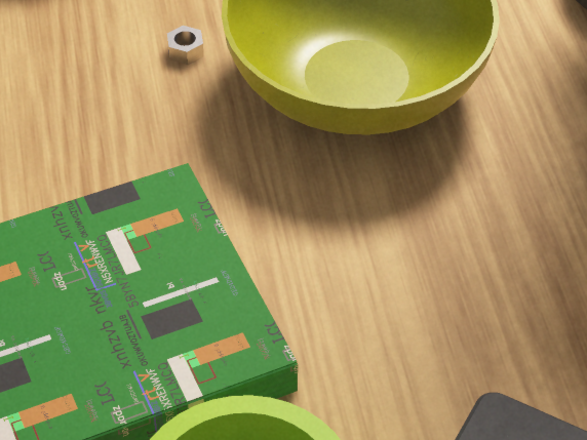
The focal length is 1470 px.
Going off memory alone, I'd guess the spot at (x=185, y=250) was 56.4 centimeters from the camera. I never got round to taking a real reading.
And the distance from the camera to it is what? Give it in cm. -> 70.8 centimeters
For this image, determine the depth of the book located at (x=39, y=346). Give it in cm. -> 67.1 centimeters
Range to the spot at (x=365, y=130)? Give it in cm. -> 75.1 centimeters
